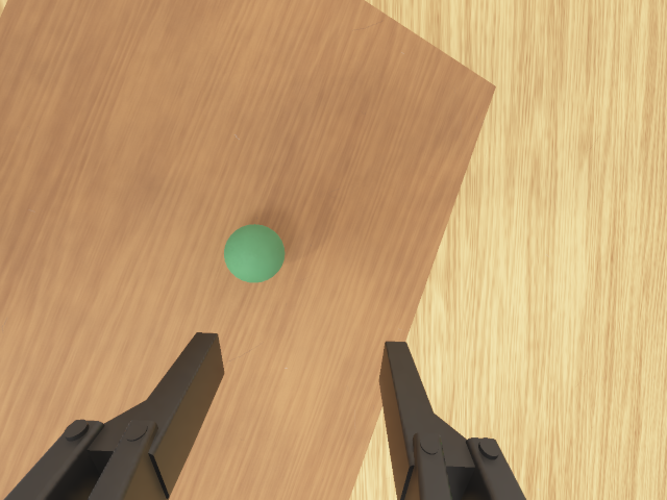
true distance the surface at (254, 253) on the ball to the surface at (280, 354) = 0.1 m
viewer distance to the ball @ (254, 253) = 0.19 m
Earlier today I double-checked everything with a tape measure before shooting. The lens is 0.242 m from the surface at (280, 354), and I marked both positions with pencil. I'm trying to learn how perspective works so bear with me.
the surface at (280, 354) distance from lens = 0.242 m
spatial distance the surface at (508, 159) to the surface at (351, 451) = 0.32 m
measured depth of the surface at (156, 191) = 0.211 m
